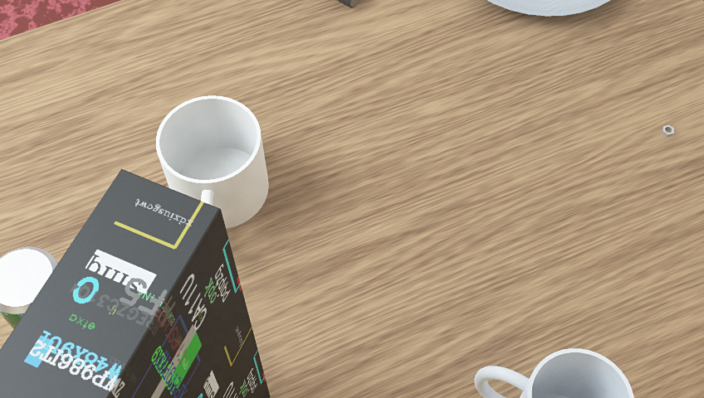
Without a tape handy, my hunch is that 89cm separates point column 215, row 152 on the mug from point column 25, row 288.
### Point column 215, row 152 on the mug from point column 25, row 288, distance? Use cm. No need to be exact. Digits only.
26

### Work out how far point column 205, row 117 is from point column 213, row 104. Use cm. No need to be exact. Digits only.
2

